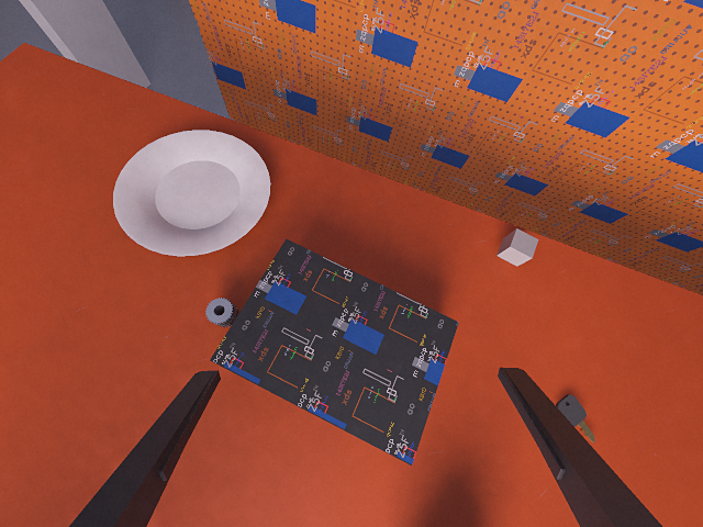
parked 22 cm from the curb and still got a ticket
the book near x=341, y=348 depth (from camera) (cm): 24
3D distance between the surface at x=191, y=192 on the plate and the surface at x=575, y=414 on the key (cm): 43.2
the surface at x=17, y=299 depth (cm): 26.1
